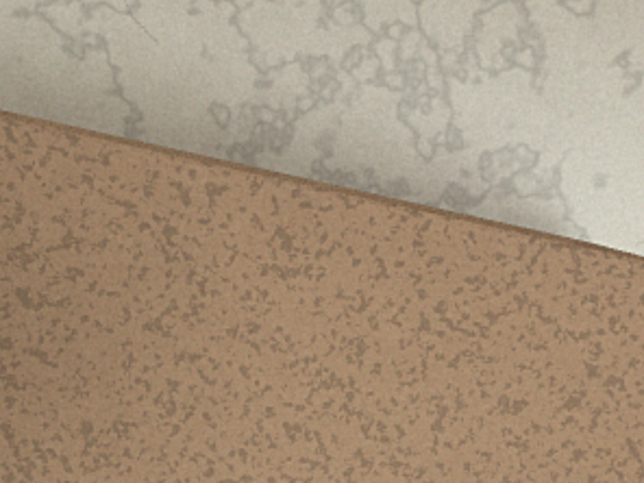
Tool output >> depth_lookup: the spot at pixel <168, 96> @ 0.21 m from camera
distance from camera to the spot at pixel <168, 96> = 0.21 m
